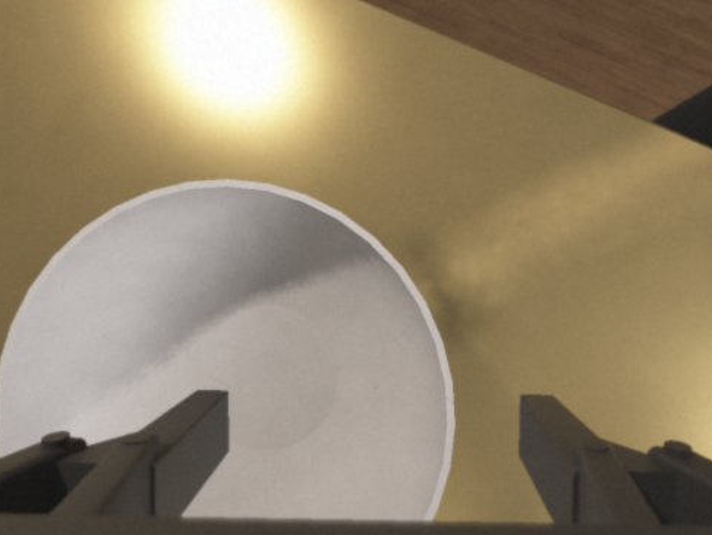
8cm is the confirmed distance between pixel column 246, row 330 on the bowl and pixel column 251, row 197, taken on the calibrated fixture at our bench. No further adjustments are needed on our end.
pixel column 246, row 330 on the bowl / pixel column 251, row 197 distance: 8cm
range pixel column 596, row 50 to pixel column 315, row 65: 92cm
